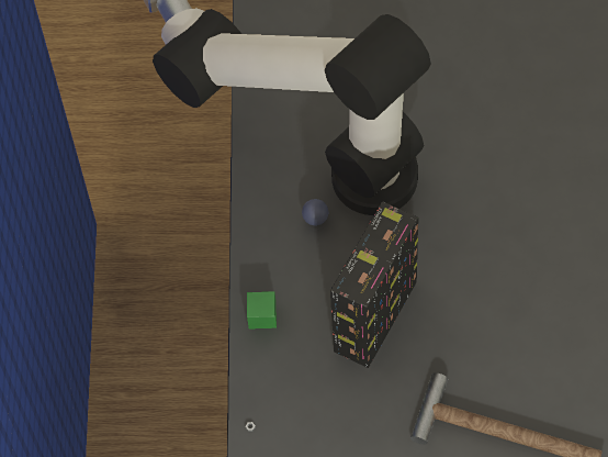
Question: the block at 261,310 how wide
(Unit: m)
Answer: 0.04 meters

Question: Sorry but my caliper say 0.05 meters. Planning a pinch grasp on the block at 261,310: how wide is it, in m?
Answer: 0.05 meters

